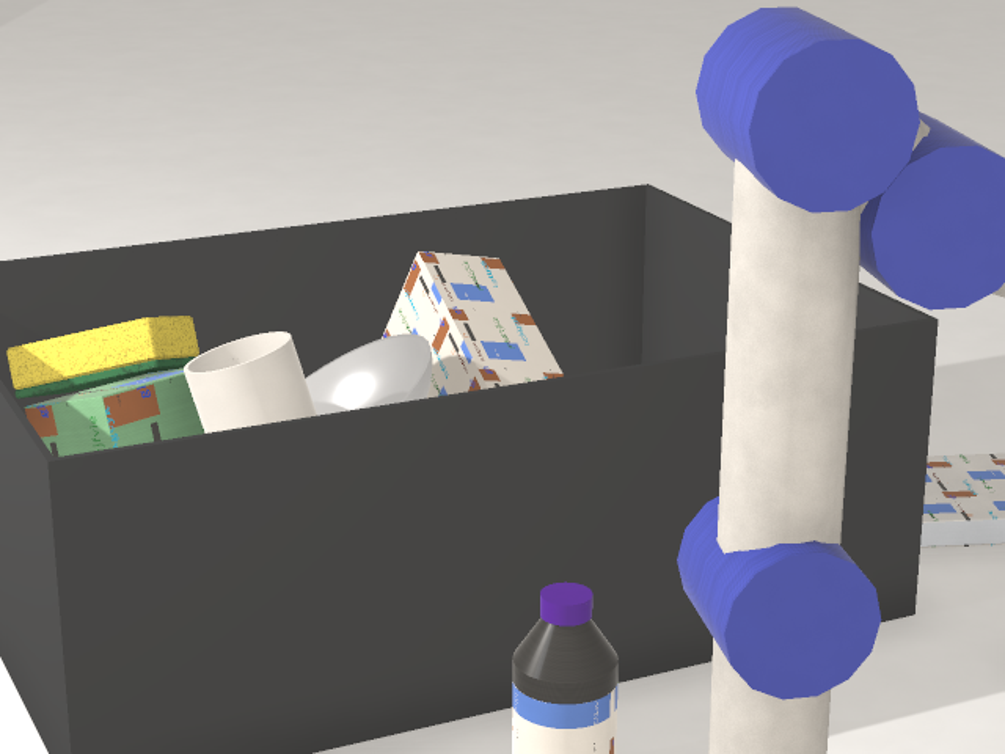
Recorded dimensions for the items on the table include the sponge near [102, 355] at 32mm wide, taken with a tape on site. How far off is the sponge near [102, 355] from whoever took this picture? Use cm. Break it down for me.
True size = 3.2 cm (given)
Opposite edges: (98, 329), (109, 381)
Size in the image = sqrt((109 - 98)**2 + (381 - 329)**2) = 53 px
Focal length ~ 2020 px
Depth = focal length * true size / size in the image = 2020 * 3.2 / 53 = 122.0 cm
